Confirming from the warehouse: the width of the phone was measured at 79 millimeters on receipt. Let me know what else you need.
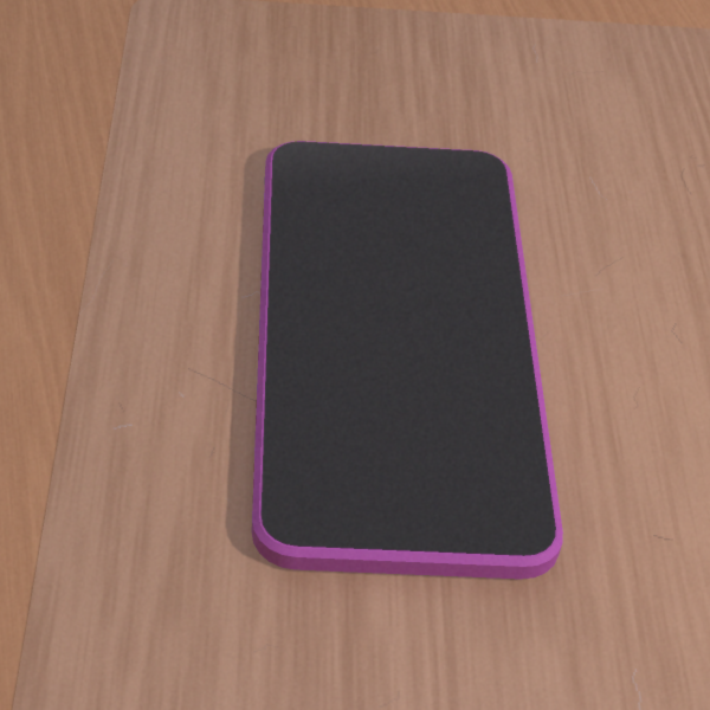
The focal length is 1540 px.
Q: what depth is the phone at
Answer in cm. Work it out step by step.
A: Actual span = 7.9 cm, as given
Opposite edges: (258, 354), (538, 364)
Apparent span = sqrt((538 - 258)^2 + (364 - 354)^2) = 280 px
Distance = focal length * actual span / apparent span = 1540 * 7.9 / 280 = 43.5 cm
